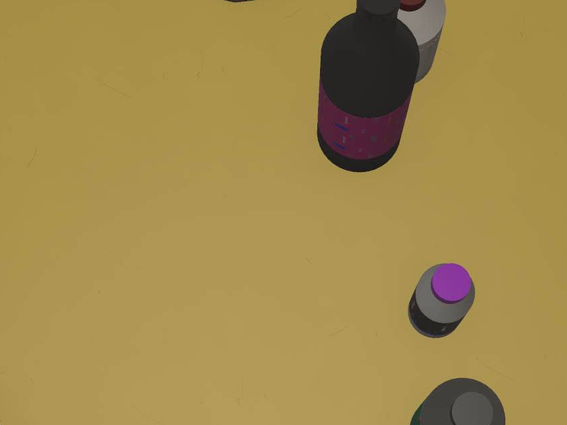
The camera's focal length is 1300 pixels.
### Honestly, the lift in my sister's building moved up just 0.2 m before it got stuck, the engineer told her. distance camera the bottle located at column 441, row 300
1.015 m

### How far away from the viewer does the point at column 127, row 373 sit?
1.124 m

